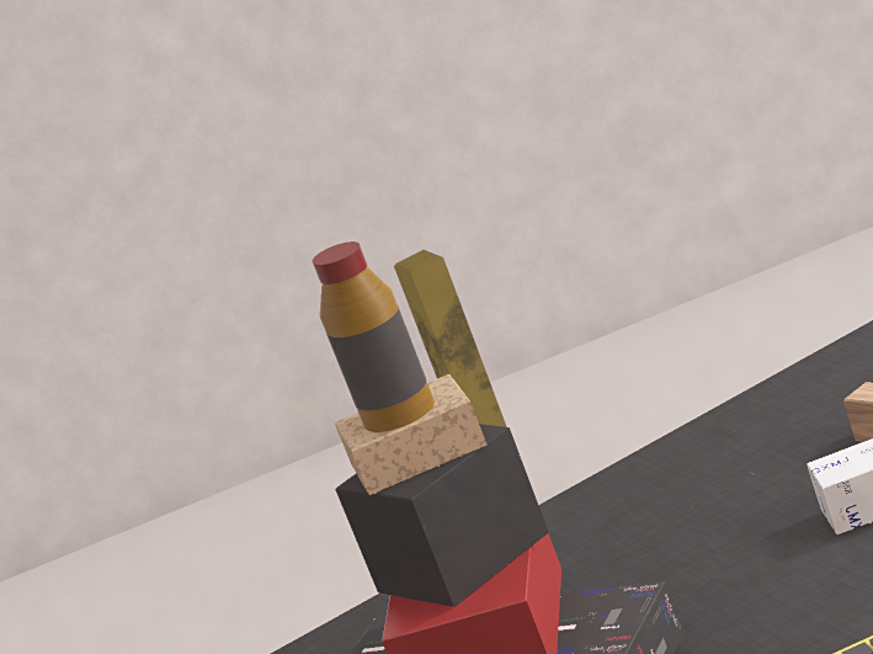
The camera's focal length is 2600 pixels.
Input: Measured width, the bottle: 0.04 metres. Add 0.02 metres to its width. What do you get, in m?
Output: 0.06 metres.
